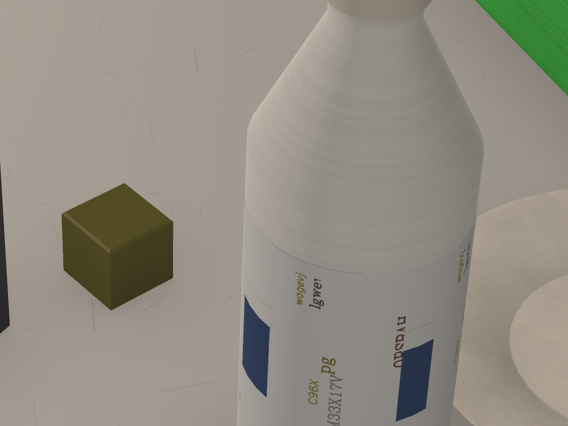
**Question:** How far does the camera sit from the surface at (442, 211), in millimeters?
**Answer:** 574 millimeters.

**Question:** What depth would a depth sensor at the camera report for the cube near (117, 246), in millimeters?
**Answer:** 733 millimeters.

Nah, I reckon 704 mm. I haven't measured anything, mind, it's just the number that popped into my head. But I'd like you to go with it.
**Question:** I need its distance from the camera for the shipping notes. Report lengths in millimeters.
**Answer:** 733 millimeters.

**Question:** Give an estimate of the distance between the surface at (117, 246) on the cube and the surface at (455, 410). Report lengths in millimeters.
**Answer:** 130 millimeters.

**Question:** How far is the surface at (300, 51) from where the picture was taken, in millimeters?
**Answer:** 574 millimeters.

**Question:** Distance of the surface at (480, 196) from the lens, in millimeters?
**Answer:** 807 millimeters.

